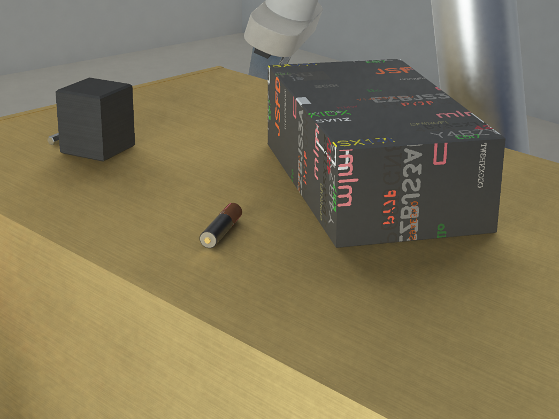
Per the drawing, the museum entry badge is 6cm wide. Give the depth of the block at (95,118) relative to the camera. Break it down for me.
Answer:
Real size ≈ 5.1 cm
Edge pixels: (58, 121), (133, 117)
Apparent size = sqrt((133 - 58)^2 + (121 - 117)^2) = 75 px
Focal length ≈ 1020 px
Depth = focal length * real size / apparent size = 1020 * 5.1 / 75 = 69.4 cm
